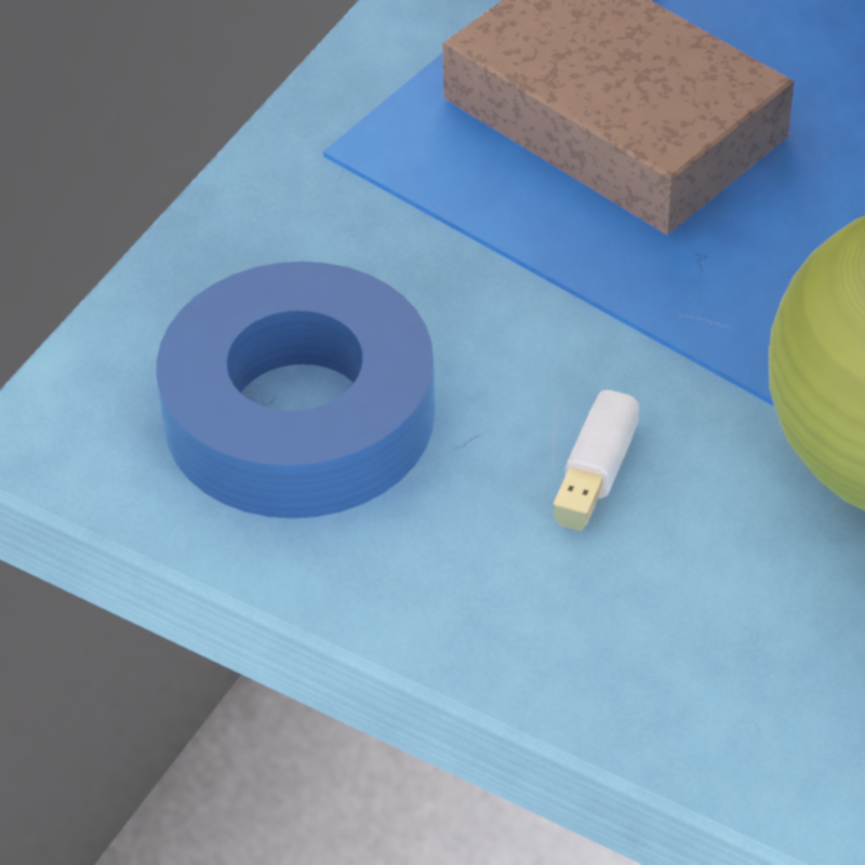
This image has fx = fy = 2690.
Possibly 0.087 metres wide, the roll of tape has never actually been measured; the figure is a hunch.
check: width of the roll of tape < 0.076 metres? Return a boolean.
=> True
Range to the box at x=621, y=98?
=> Maybe 0.684 metres.
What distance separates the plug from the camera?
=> 0.619 metres.
